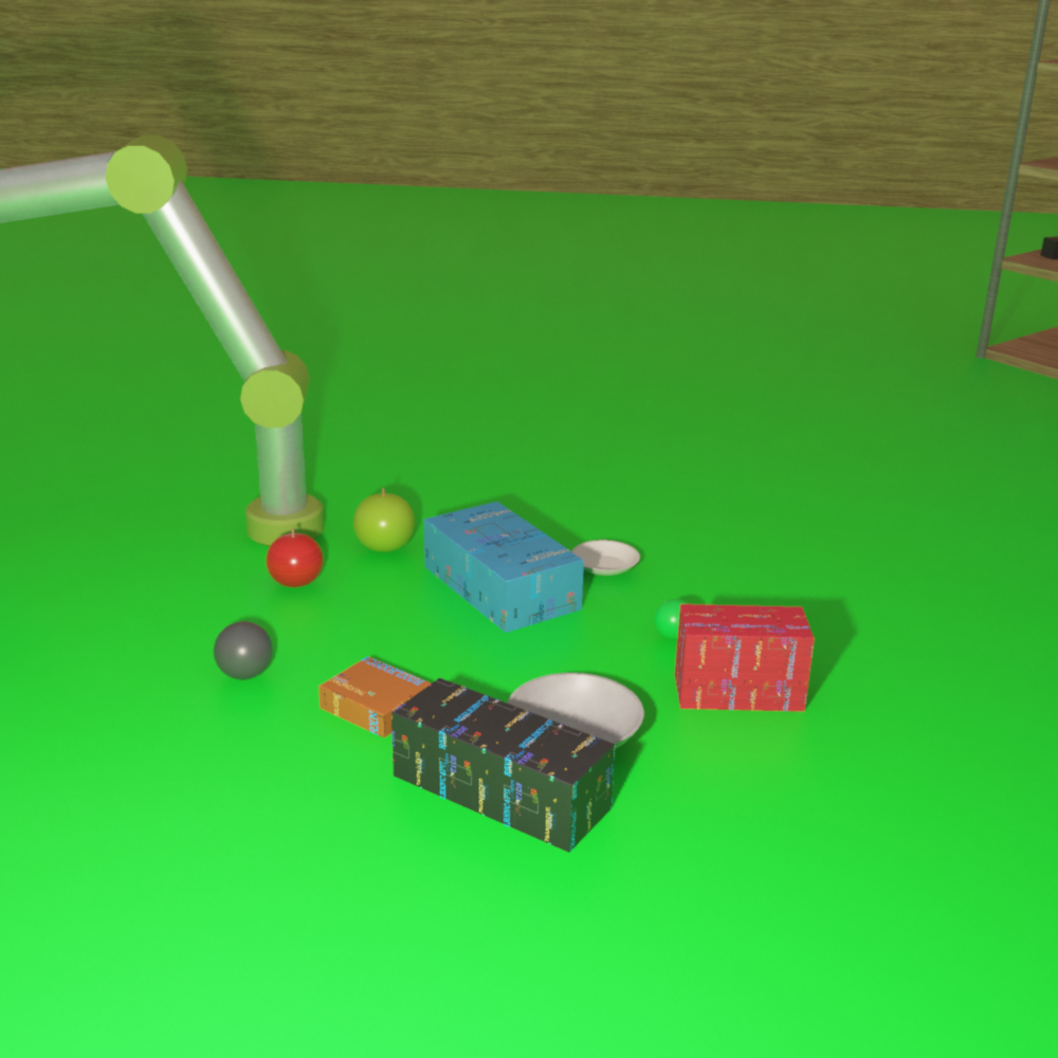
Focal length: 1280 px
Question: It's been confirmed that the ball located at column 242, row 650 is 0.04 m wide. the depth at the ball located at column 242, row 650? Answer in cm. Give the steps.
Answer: Actual size = 4.0 cm, as given
Edges: (221, 671), (263, 629)
Apparent size = sqrt((263 - 221)^2 + (671 - 629)^2) = 59 px
Depth = focal length * actual size / apparent size = 1280 * 4.0 / 59 = 86.8 cm
